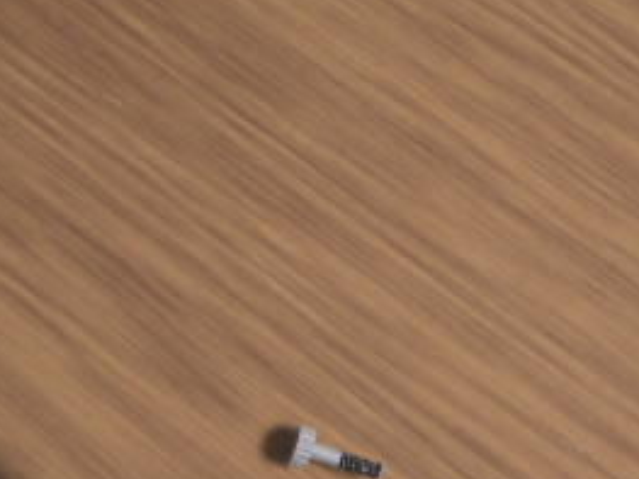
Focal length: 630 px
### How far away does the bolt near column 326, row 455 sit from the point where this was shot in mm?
204 millimetres or so.

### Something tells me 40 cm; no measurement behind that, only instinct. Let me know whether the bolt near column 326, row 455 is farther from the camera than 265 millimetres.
No

